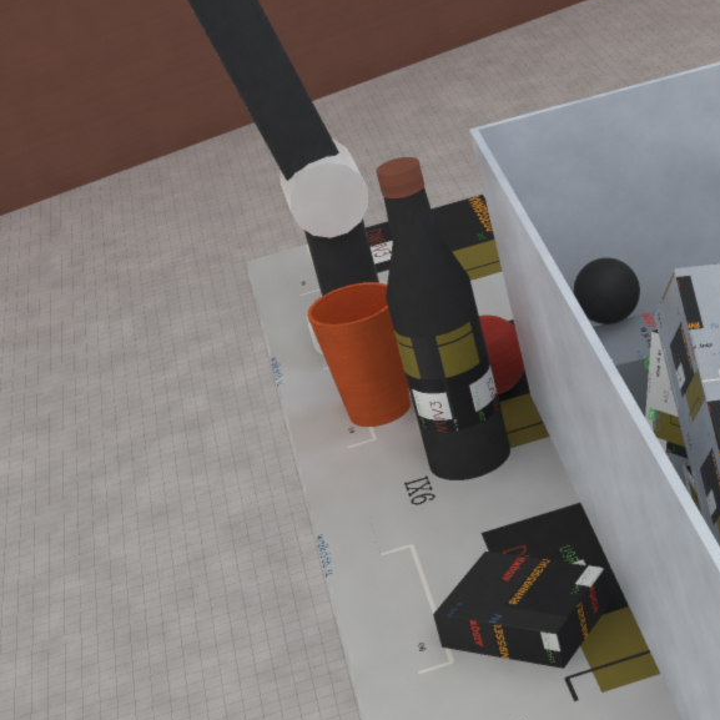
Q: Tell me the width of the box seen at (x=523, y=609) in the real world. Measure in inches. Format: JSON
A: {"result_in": 3.6}
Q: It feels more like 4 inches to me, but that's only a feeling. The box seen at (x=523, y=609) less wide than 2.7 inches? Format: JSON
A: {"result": false}
